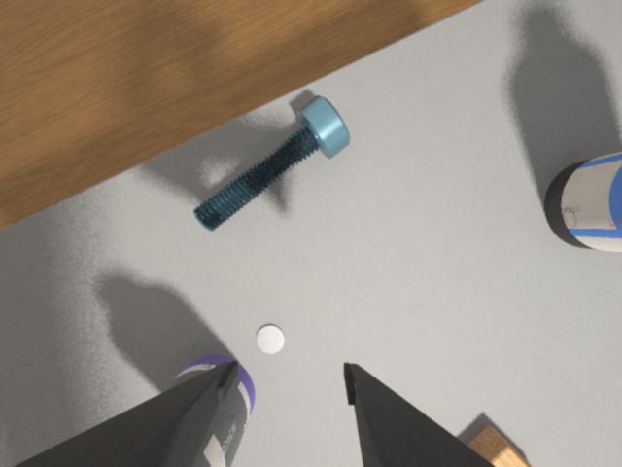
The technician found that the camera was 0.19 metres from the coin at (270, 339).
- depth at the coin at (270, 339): 0.19 metres
